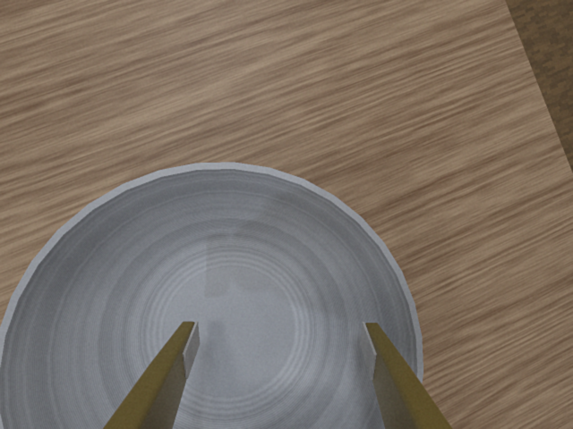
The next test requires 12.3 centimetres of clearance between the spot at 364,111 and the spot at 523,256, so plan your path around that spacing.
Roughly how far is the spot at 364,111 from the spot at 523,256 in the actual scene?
14.8 centimetres
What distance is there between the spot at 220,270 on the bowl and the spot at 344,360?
8.9 centimetres
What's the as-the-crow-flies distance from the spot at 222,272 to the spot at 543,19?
149.2 centimetres
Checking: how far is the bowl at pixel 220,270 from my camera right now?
19.5 centimetres
